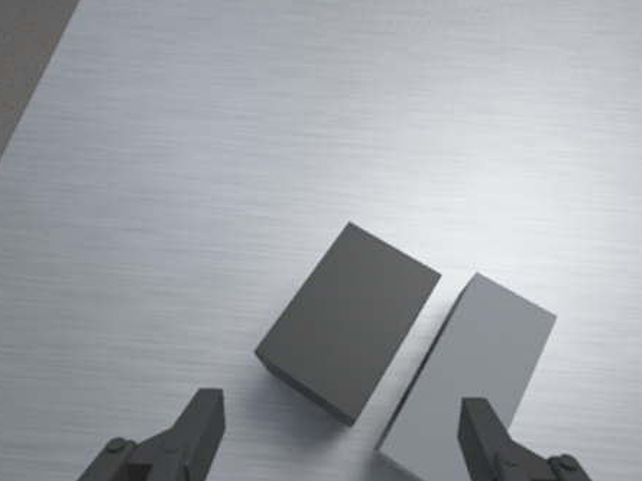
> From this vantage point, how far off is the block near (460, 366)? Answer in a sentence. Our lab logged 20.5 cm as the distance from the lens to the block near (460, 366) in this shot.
The camera is 20.5 cm from the block near (460, 366).
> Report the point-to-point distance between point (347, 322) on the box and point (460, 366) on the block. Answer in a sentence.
It comes to 5.9 cm.
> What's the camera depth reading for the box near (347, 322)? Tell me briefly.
Depth: 20 cm.
